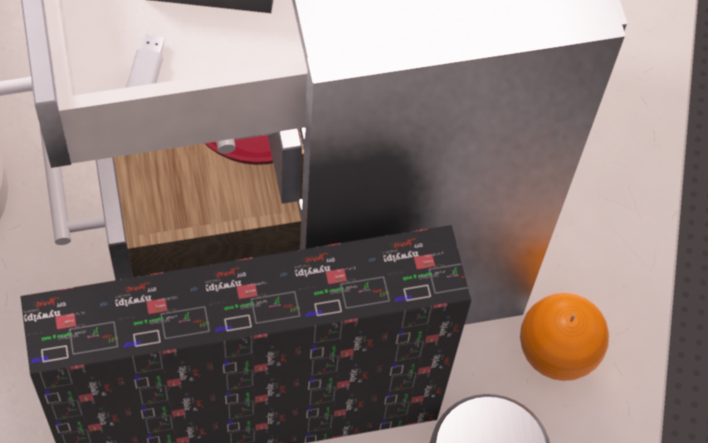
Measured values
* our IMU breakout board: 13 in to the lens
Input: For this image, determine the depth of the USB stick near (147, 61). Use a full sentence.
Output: The USB stick near (147, 61) has a depth from the camera of 36.1 in.
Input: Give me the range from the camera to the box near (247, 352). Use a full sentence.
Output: Along the camera's viewing axis, the box near (247, 352) is 37.5 in out.
